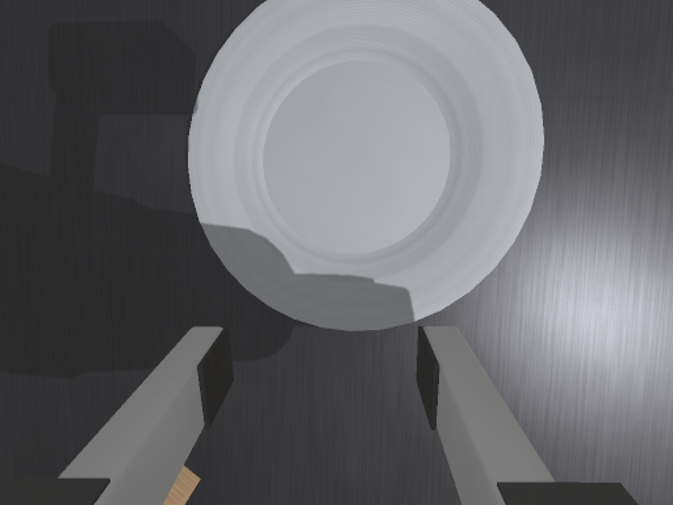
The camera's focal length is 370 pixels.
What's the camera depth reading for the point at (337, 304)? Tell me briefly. About 183 millimetres.
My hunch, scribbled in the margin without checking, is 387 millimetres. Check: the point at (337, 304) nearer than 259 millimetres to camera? Yes.
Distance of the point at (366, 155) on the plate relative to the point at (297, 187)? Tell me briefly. Just about 39 millimetres.
